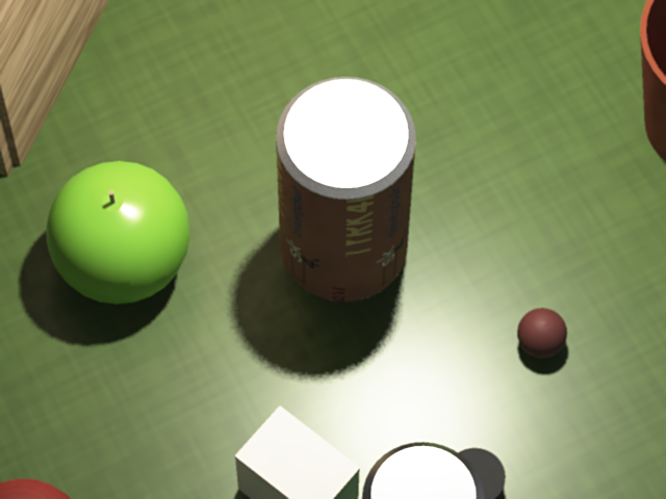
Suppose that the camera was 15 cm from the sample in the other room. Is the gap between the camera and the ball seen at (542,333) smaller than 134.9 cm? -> yep
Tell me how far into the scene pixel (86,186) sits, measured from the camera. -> 113.4 cm
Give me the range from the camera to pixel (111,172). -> 113.9 cm
